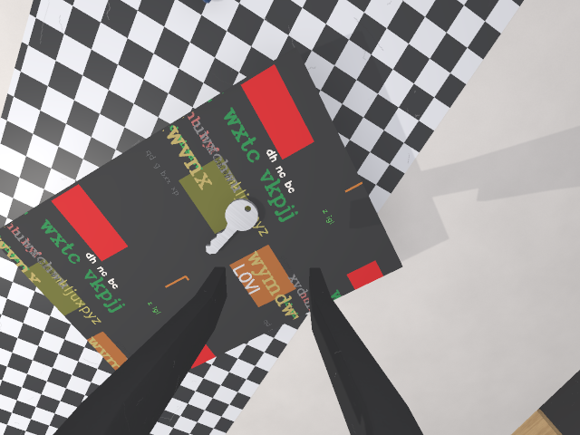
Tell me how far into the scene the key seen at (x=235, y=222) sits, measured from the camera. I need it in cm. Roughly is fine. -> 19 cm
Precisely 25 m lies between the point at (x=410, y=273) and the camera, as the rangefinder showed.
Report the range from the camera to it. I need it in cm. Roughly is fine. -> Roughly 25 cm. The 25 m figure must have the wrong number or unit.
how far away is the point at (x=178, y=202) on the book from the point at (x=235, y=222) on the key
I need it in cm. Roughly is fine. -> 4 cm
